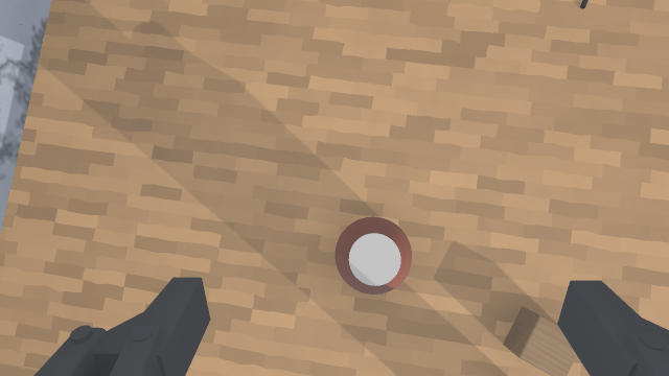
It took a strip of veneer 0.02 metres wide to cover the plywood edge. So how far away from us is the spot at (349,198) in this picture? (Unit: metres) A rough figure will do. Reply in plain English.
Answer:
Measured from the camera, the spot at (349,198) is 0.34 metres away.
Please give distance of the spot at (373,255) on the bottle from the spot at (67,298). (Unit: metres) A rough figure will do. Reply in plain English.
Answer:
Taking depth into account, the spot at (373,255) on the bottle and the spot at (67,298) are 0.3 metres apart.
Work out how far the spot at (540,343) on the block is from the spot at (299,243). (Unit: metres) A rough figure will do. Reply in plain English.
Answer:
The vector from the spot at (540,343) on the block to the spot at (299,243) has a length of 0.2 metres.
